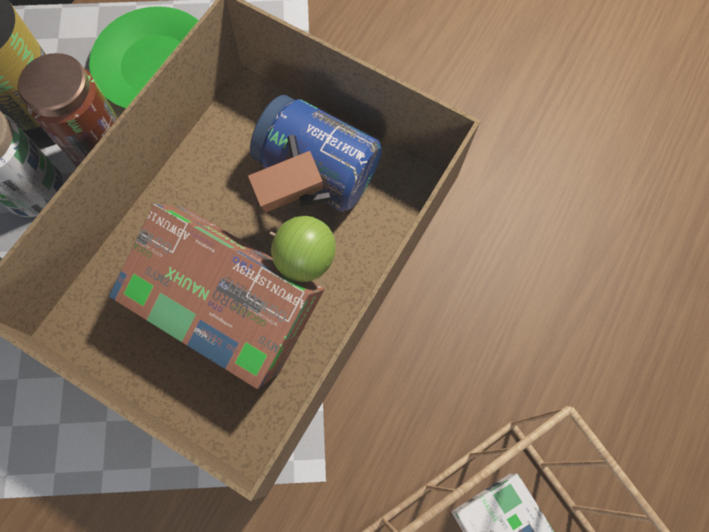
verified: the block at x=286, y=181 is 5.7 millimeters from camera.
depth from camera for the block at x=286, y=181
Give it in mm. It looks closer to 566 millimeters, so I'd double-check that 5.7 millimeters.
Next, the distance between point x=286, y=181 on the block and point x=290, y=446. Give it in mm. 241 millimeters
